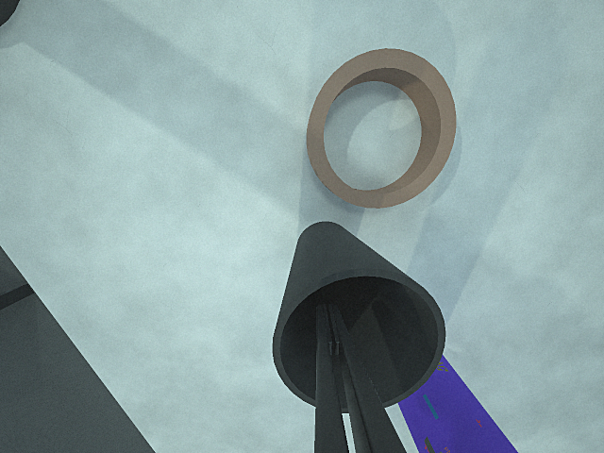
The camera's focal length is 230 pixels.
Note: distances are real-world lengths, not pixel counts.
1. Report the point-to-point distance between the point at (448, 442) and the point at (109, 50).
32.2cm
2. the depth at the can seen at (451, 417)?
14.5cm
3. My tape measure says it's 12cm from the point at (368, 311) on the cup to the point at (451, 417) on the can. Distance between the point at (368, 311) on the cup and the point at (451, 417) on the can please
12cm
